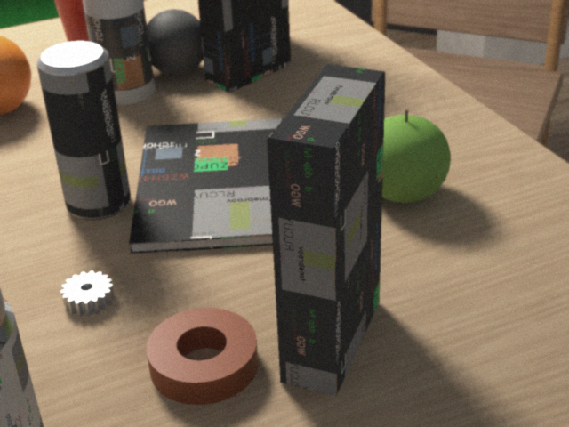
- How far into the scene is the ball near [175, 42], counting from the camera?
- ~35.8 inches.
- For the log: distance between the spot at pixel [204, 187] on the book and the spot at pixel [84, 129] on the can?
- ~4.5 inches.
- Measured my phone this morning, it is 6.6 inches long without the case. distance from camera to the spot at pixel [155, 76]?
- ~37.6 inches.
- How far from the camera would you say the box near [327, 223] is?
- ~19.5 inches.
